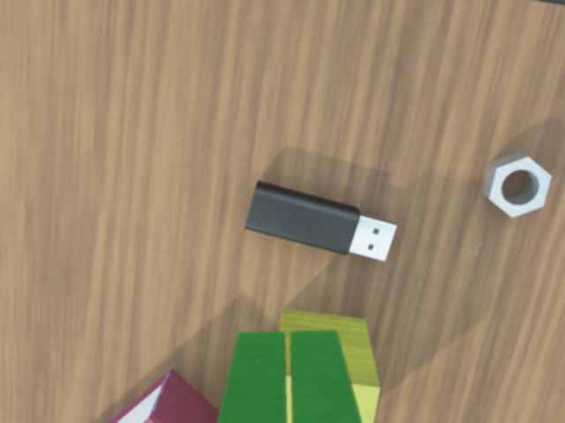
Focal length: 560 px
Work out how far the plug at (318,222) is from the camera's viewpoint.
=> around 16.8 cm
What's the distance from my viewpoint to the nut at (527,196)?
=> around 16.8 cm
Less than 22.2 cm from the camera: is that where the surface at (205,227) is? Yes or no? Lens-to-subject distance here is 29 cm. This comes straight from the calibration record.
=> no
